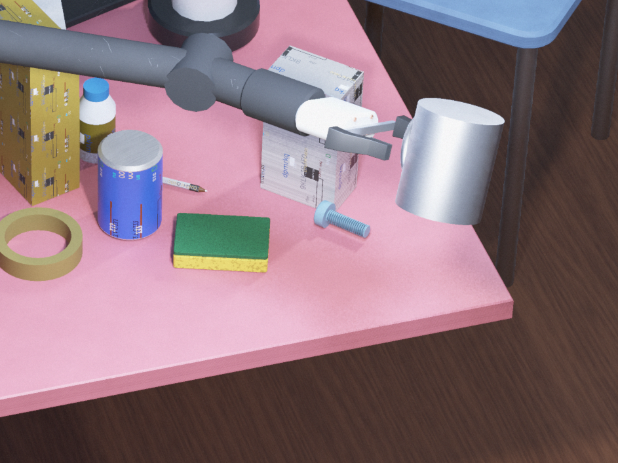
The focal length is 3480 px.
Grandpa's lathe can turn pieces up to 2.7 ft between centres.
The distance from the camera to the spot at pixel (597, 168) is 17.1 ft.
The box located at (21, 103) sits 13 ft from the camera.
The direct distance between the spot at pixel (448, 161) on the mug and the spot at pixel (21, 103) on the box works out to 2.2 ft.
